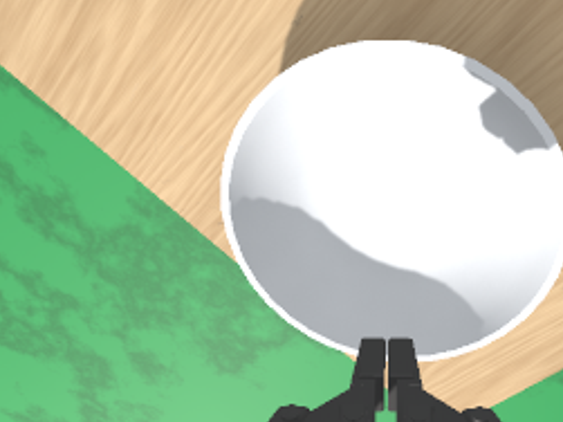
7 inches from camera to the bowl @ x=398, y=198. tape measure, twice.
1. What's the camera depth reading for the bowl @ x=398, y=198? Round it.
7 inches.
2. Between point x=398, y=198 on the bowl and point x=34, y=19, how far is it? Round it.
Around 6 inches.
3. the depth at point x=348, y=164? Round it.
Around 7 inches.
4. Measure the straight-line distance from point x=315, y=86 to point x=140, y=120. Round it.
Around 3 inches.
